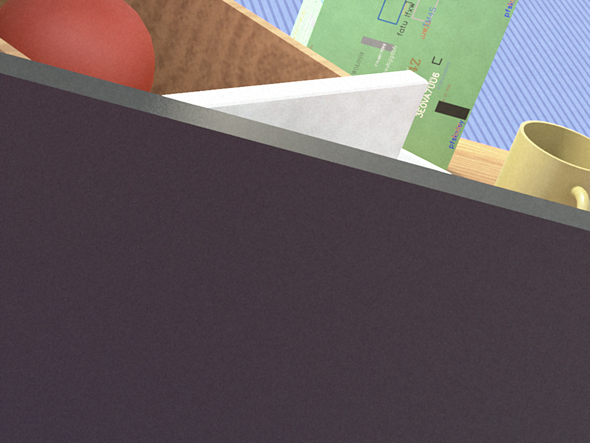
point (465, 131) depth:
473 cm
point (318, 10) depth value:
168 cm
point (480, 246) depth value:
78 cm
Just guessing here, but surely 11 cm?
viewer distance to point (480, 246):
78 cm
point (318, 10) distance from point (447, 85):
13 cm
